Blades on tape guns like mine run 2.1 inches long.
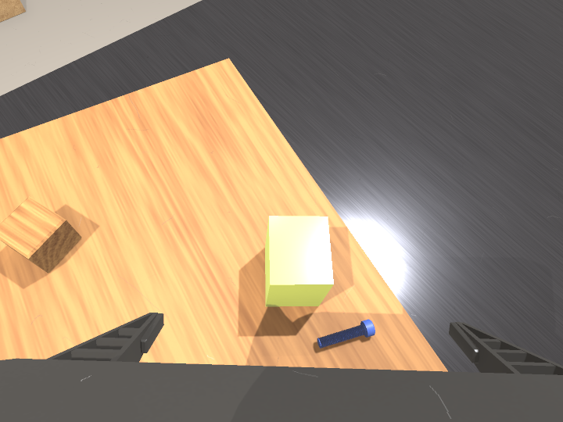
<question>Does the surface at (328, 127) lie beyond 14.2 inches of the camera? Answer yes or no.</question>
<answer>no</answer>
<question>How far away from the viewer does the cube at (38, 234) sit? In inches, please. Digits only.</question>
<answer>8.7</answer>
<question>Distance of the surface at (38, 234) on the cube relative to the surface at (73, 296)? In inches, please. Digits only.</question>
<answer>1.6</answer>
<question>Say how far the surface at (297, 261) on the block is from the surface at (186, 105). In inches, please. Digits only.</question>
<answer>6.3</answer>
